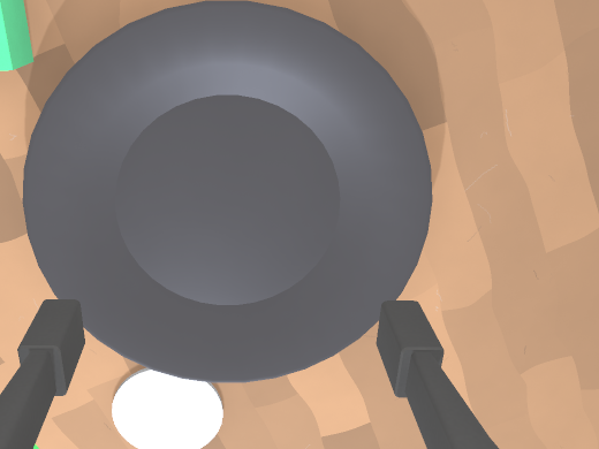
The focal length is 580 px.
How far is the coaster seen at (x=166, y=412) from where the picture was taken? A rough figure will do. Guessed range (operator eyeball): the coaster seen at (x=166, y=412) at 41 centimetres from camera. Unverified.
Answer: 45 centimetres
